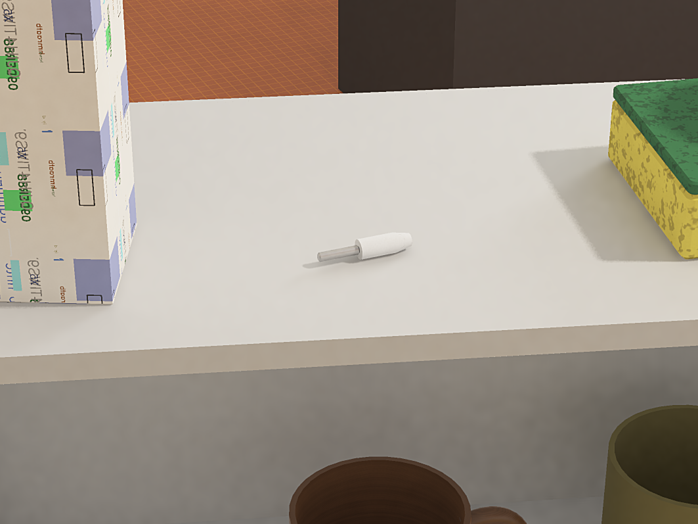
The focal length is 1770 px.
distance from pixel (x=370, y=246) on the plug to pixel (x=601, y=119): 17.9 cm
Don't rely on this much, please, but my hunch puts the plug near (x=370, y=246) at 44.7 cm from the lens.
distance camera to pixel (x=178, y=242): 75.1 cm
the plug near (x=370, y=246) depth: 73.4 cm
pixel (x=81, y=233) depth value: 69 cm
